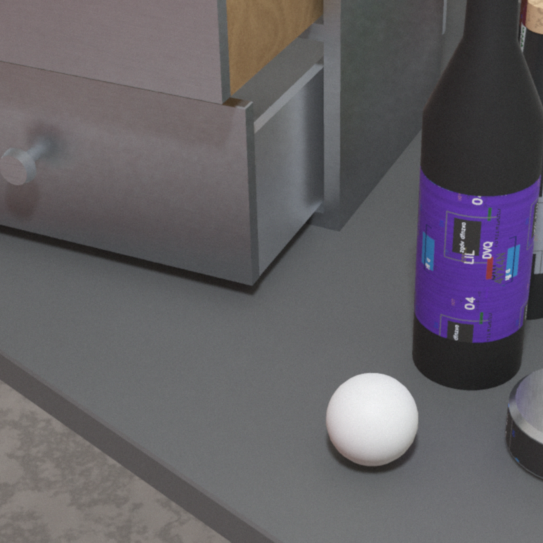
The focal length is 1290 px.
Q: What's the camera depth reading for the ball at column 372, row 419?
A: 30.1 inches.
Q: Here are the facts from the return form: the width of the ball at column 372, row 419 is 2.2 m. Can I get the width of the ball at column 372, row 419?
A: I think there's been a mix-up: it looks like 2.2 inches, not 2.2 m.
